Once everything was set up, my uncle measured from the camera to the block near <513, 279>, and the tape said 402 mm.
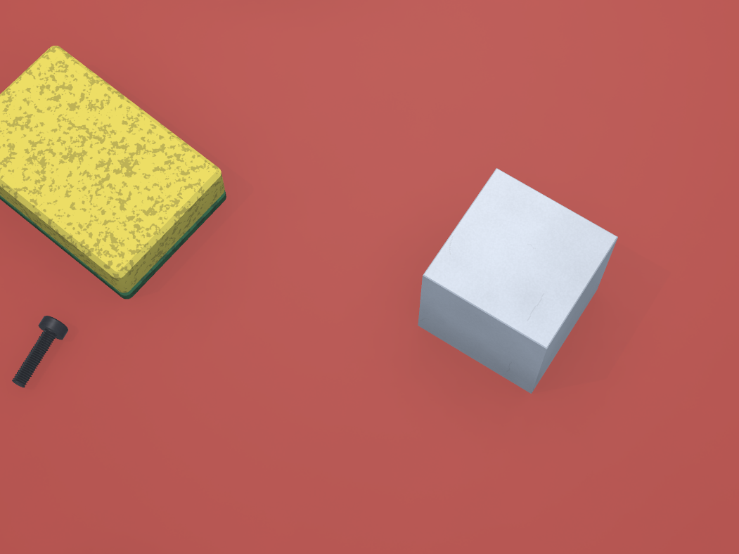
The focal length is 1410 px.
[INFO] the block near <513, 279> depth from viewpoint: 402 mm.
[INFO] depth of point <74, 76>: 453 mm.
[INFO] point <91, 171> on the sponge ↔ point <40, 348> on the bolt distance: 57 mm.
